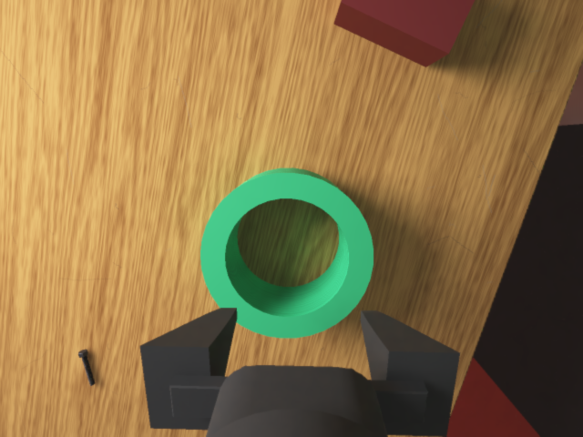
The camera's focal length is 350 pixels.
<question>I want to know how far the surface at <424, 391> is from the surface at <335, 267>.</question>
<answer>136 mm</answer>
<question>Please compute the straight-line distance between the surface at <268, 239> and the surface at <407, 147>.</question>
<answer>120 mm</answer>
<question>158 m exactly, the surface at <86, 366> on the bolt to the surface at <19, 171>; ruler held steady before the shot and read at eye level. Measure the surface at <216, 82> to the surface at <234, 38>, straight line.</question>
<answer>31 mm</answer>
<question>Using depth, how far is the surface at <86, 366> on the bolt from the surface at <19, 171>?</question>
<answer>Roughly 158 mm. The 158 m figure must have the wrong number or unit.</answer>
